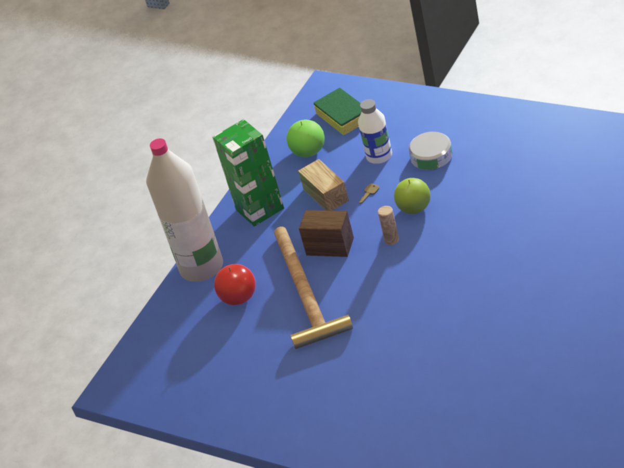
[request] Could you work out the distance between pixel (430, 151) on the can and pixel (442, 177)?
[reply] 0.06 meters.
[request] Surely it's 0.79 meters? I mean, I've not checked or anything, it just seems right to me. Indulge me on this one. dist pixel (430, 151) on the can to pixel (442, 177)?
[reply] 0.06 meters.
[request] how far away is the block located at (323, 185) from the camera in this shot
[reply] 2.85 meters.
